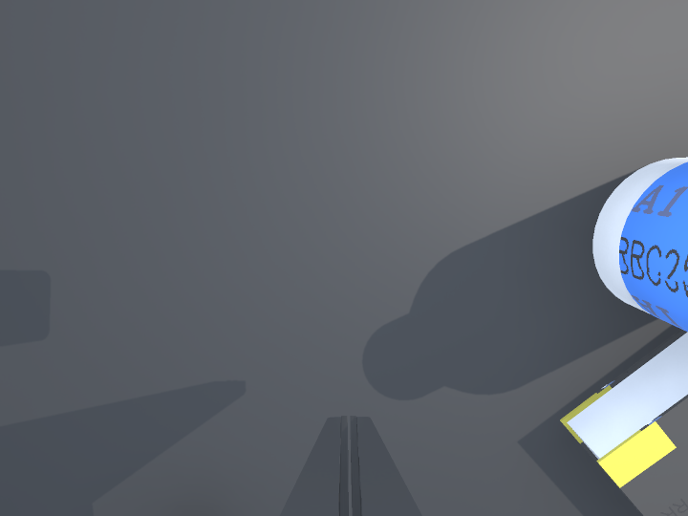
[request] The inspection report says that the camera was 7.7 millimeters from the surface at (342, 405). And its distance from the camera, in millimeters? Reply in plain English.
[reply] That 7.7 millimeters doesn't fit this picture. I'd estimate 172 millimeters.
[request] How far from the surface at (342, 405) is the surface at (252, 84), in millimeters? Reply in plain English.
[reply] Roughly 123 millimeters.
